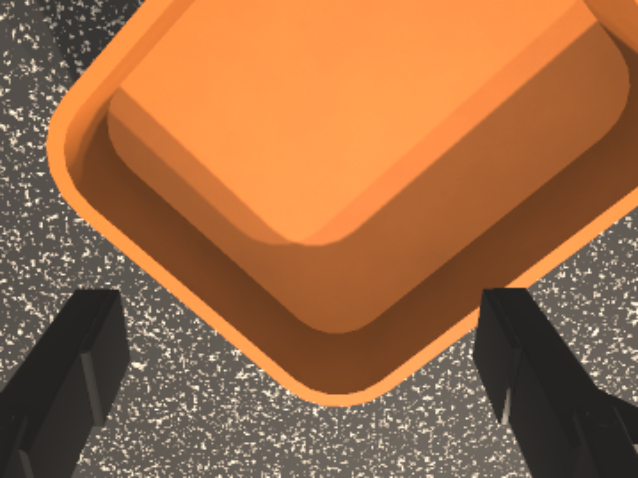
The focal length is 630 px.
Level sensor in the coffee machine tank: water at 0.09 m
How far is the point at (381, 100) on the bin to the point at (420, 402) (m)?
0.172 m
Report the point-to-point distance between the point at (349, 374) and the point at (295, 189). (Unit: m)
0.091 m
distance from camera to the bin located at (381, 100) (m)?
0.282 m
